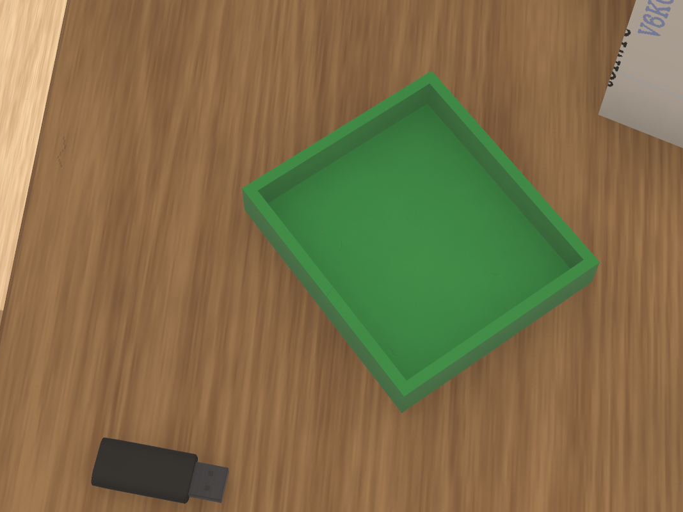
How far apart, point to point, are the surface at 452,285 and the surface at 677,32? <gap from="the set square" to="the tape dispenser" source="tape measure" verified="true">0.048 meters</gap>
0.123 meters.
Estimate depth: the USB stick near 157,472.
0.502 meters.
